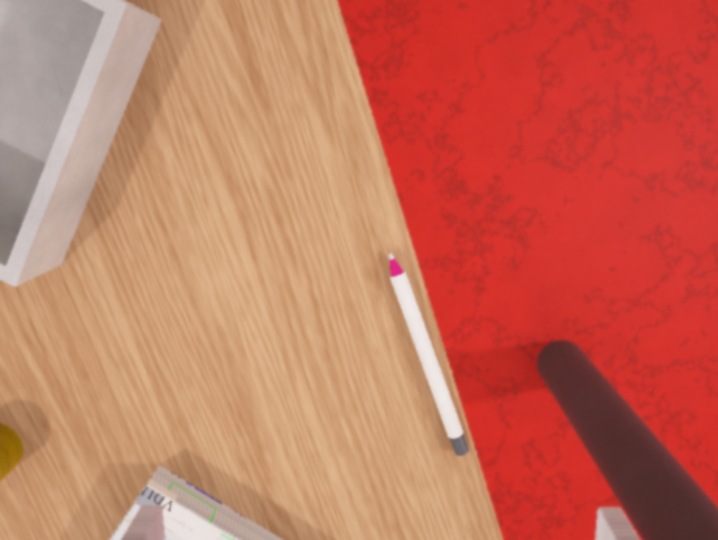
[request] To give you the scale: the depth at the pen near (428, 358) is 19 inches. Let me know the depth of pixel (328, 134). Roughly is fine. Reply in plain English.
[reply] The camera is separated from pixel (328, 134) by 18 inches.
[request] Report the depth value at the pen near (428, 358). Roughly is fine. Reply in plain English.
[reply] The z-distance from the camera to the pen near (428, 358) is 19 inches.
